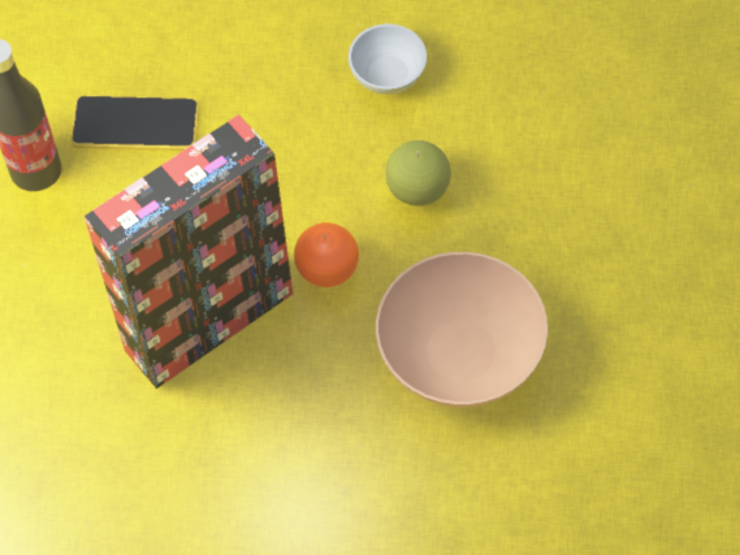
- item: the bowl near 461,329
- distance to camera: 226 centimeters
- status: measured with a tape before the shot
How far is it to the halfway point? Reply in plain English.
It works out to 113 centimeters.
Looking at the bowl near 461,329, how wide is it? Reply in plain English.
18 centimeters wide.
